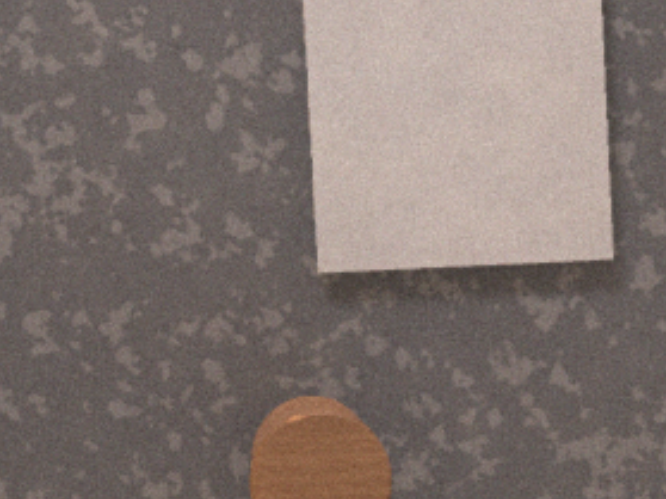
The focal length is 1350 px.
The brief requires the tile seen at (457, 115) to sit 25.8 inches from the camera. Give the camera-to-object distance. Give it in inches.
That's 15.9 inches.
